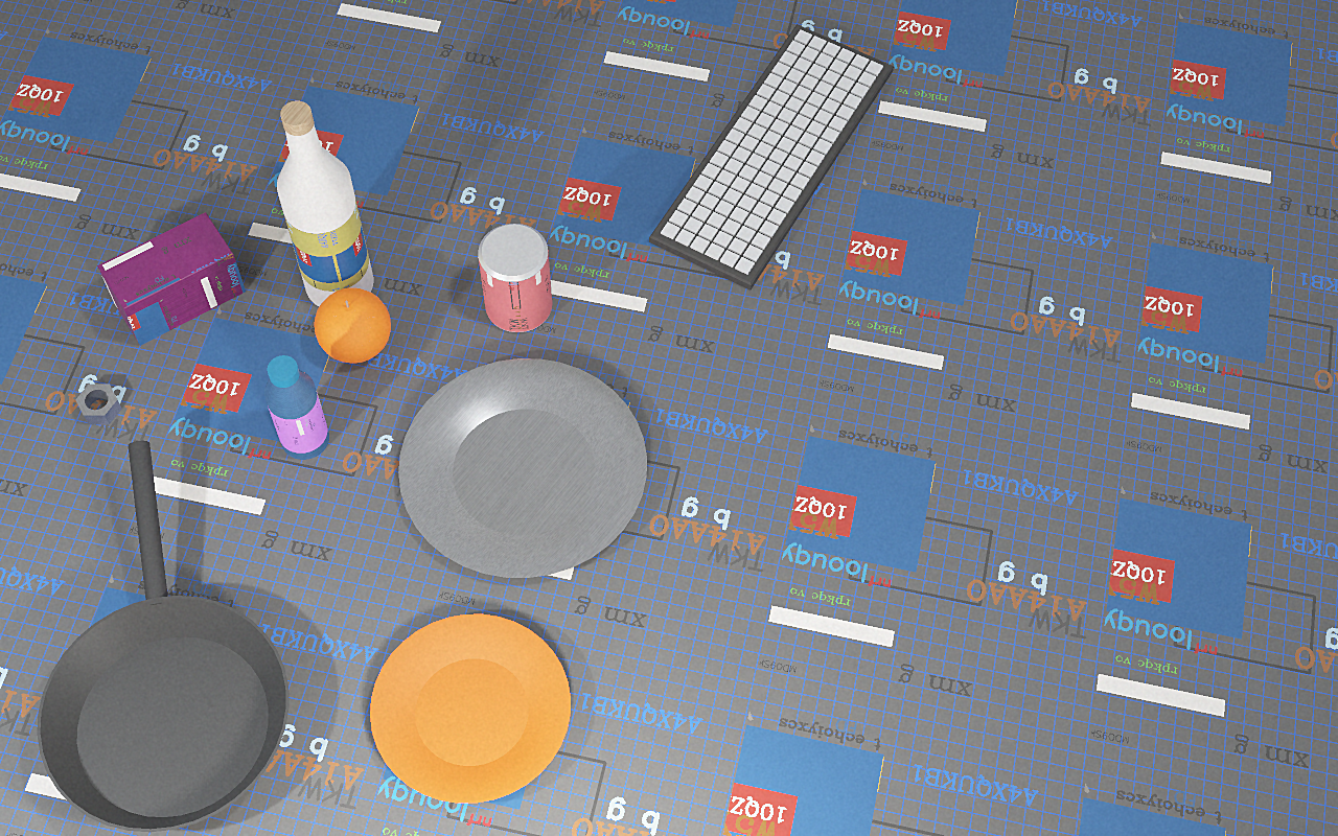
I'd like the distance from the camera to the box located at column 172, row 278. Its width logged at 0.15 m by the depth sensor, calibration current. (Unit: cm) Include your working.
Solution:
Actual size ≈ 15.0 cm (from the question)
Endpoints: (116, 307), (230, 250)
Size in pixels = √((230 − 116)² + (307 − 250)²) = 127 px
Focal length ≈ 1920 px
Depth = focal length × actual size / size in pixels = 1920 × 15.0 / 127 = 226.8 cm
